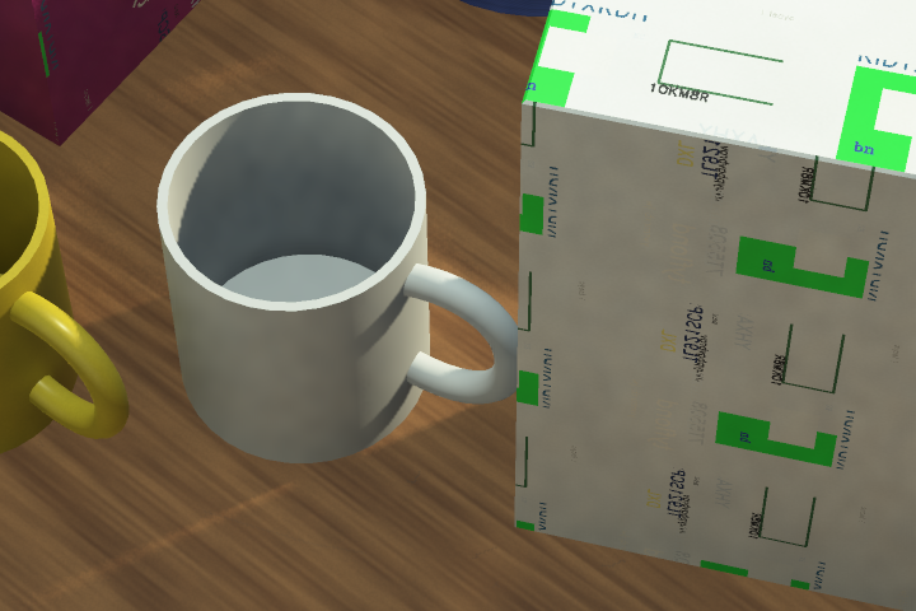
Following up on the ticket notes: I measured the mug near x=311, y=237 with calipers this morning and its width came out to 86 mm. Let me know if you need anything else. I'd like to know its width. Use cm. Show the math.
Physical size = 8.6 cm (from the question)
So the width is 8.6 cm.
